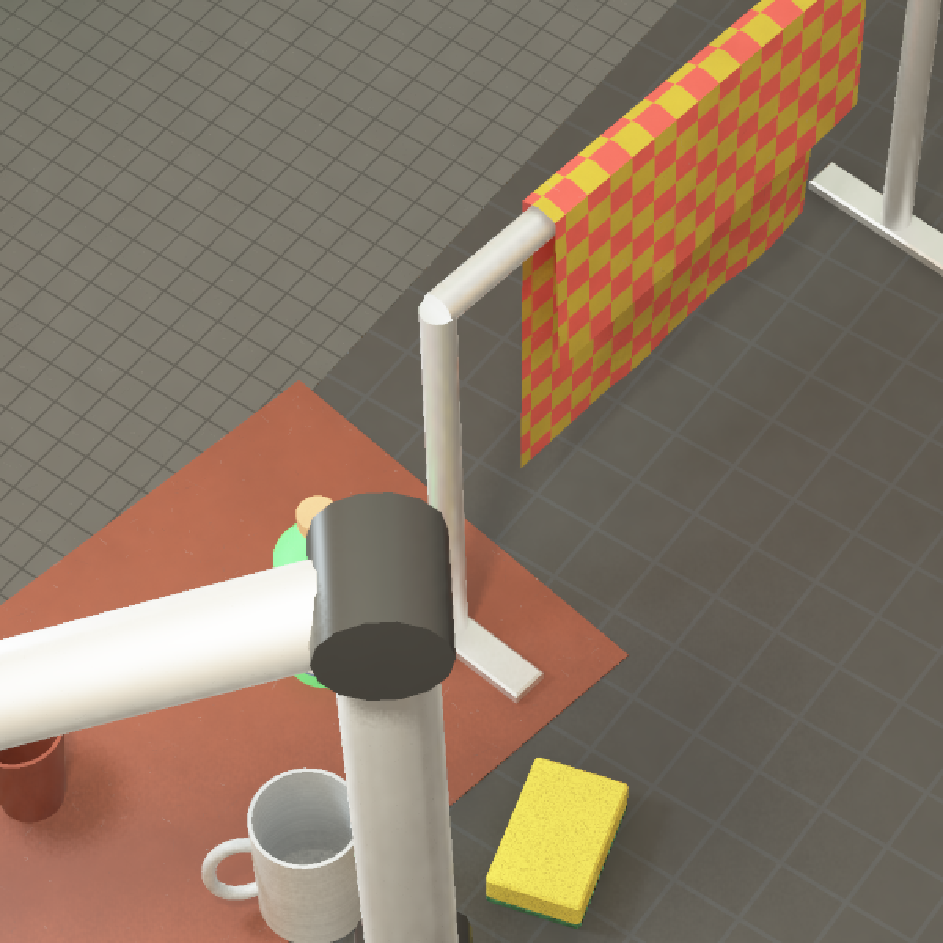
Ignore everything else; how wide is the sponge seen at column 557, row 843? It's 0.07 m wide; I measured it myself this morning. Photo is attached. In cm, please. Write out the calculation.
Actual size: about 7.0 cm (your figure)
No estimate is needed, so the answer is 7.0 cm.
